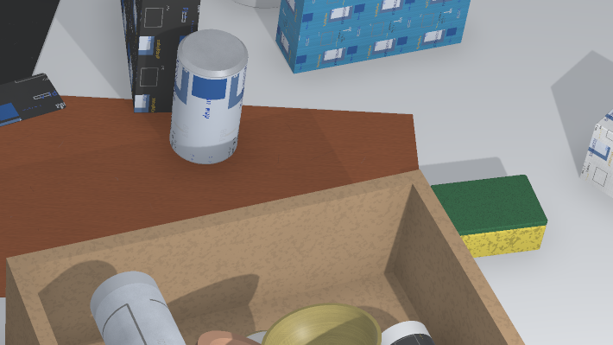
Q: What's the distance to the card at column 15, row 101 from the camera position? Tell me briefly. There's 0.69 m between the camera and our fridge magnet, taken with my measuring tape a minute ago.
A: Roughly 1.95 m.
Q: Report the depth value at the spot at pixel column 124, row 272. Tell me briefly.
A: About 1.63 m.
